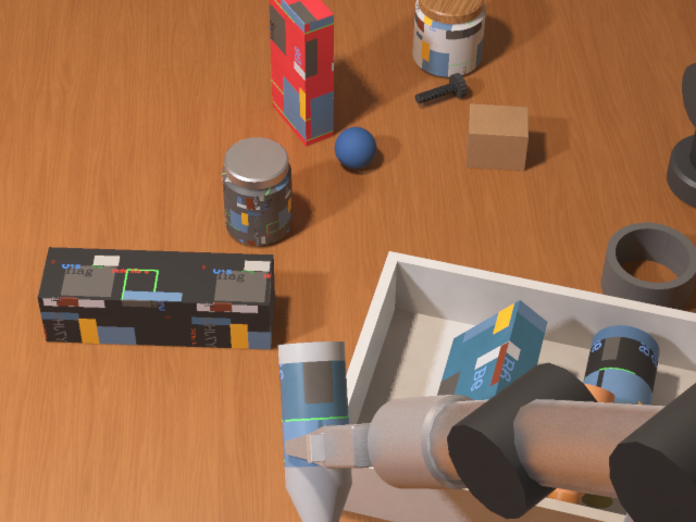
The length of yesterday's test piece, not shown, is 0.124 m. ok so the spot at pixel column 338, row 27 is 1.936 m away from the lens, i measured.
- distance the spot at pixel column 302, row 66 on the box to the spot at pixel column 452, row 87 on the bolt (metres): 0.212
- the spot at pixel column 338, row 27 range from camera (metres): 1.936
